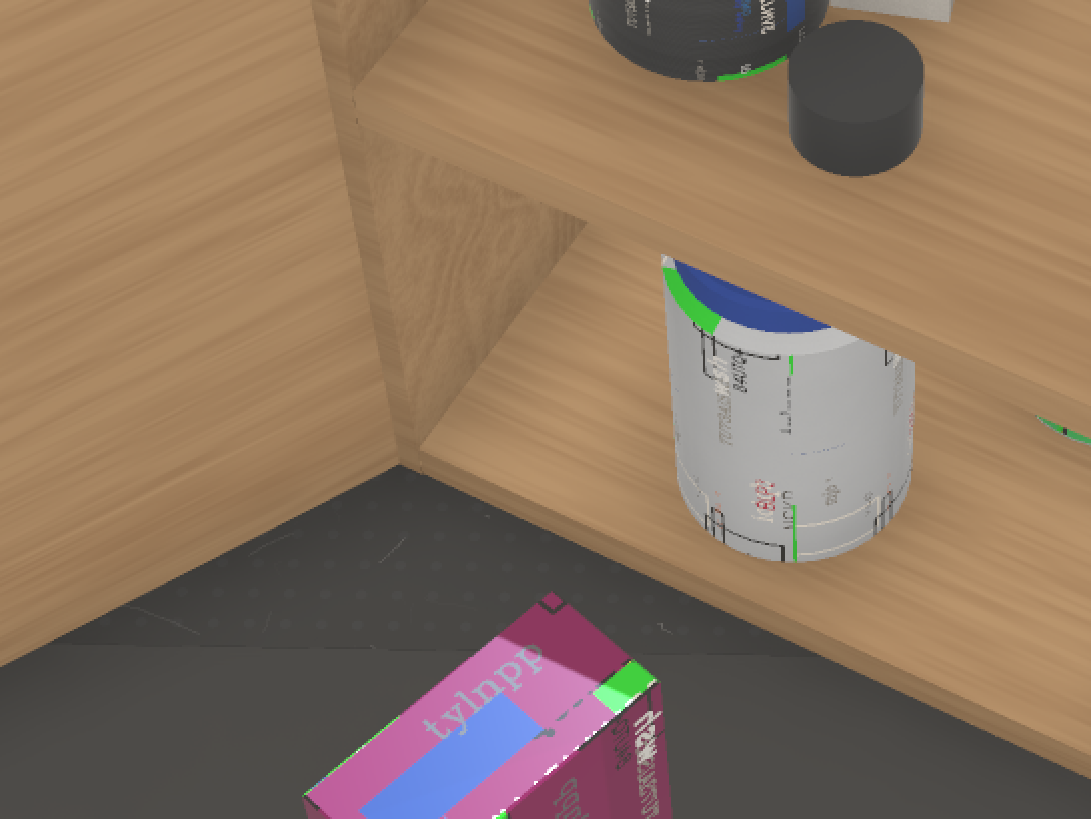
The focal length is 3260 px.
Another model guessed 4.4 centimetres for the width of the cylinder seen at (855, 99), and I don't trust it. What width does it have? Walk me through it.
Depth: about 95.4 cm
Edge pixels: (789, 98), (921, 98)
Span in pixels = 921 - 789 = 132 px
Actual span = depth * span in pixels / focal length = 95.4 * 132 / 3260 = 3.9 cm
